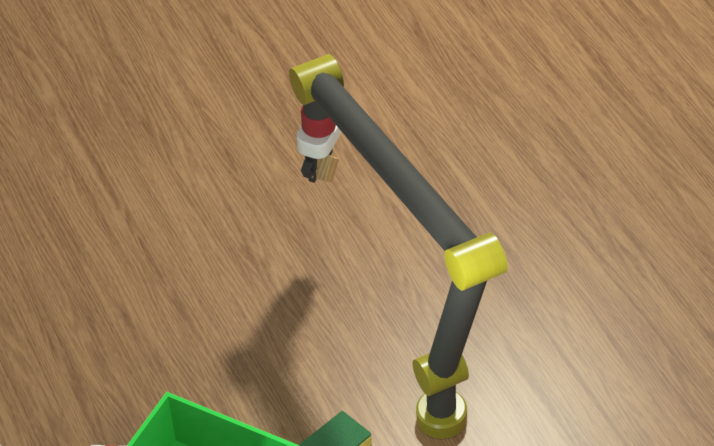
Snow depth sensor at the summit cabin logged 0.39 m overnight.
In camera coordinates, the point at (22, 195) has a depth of 3.86 m.
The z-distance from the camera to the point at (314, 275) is 3.7 m.
